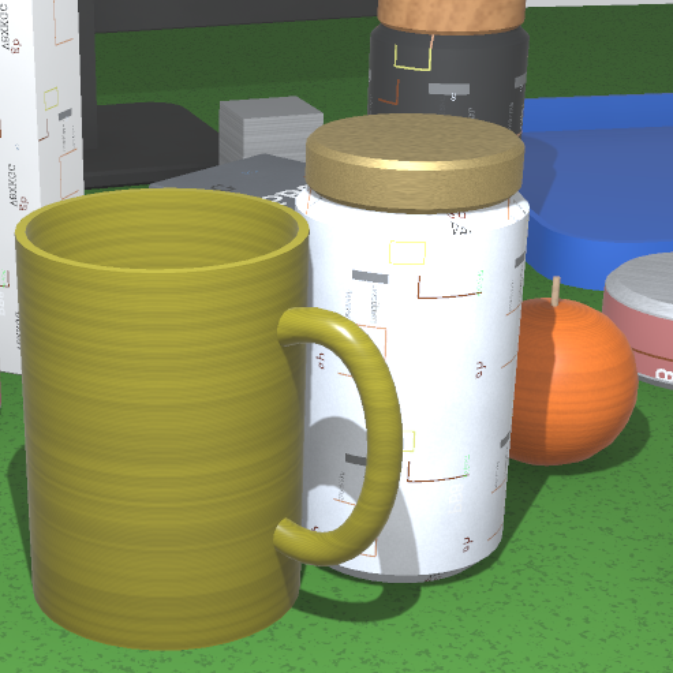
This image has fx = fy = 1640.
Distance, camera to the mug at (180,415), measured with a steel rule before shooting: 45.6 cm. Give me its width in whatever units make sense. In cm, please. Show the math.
Distance from the camera = 45.6 cm (your figure)
Edges: (25, 426), (399, 407)
Span in pixels = √((399 − 25)² + (426 − 407)²) = 374 px
True span = distance from the camera × span in pixels ÷ focal length = 45.6 × 374 ÷ 1640 = 10.4 cm
